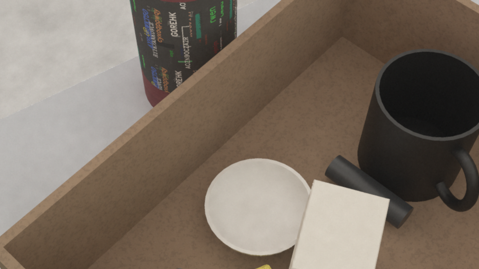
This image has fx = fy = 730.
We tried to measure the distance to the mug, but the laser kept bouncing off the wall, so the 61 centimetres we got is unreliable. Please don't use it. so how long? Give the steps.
Depth ≈ 60.3 cm
Opposite edges: (412, 201), (442, 51)
Span in the image = √((442 − 412)² + (201 − 51)²) = 153 px
Physical span = depth × span in the image ÷ focal length = 60.3 × 153 ÷ 730 = 12.6 cm
